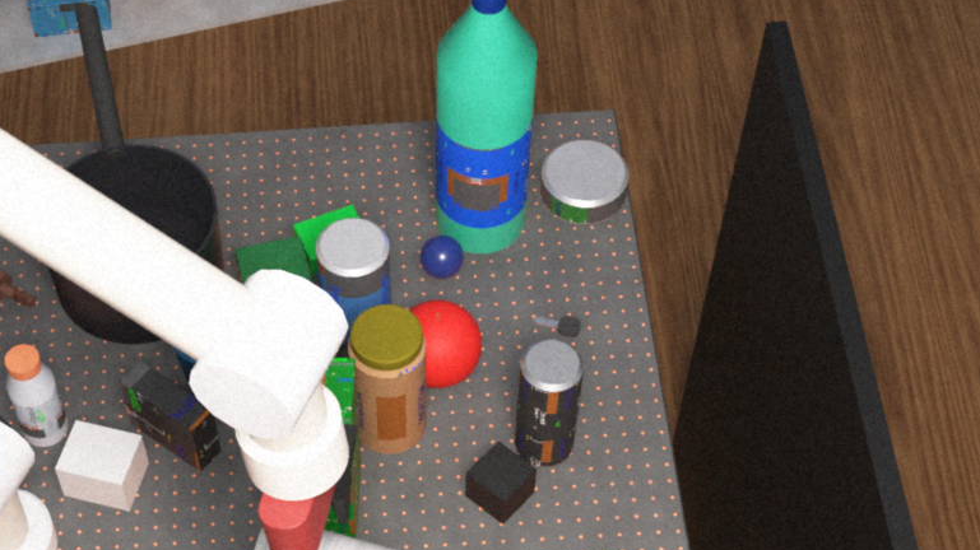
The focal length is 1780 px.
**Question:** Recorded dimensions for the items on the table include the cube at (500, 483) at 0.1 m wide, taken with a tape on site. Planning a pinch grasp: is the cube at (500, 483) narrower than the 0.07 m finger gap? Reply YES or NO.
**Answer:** NO

